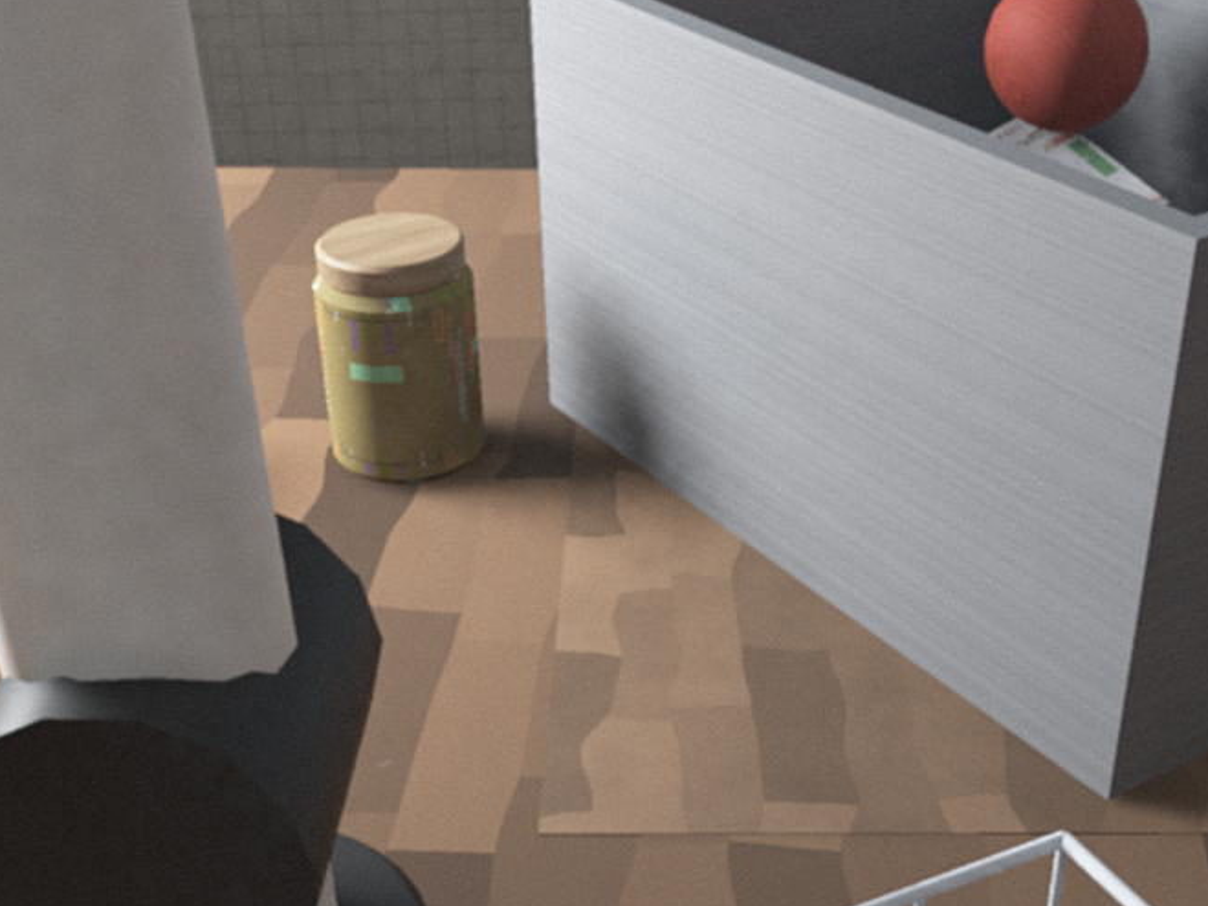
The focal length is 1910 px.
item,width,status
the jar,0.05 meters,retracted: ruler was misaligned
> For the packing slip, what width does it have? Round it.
about 0.07 meters
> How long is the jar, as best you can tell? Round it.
about 0.13 meters
